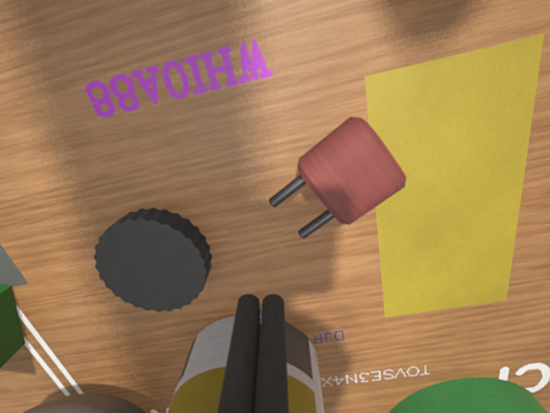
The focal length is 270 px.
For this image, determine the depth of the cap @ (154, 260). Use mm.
124 mm.
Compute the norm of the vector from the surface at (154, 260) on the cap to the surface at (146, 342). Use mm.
70 mm.
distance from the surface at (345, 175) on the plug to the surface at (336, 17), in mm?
55 mm.
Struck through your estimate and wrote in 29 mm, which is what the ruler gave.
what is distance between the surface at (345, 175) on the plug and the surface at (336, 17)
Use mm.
29 mm.
